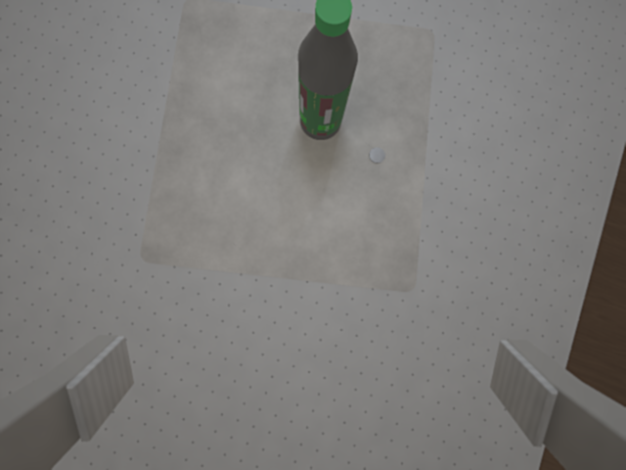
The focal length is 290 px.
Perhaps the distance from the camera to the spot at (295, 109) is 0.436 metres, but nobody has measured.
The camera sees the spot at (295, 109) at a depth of 0.422 metres.
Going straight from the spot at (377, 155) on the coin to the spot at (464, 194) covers 0.136 metres.
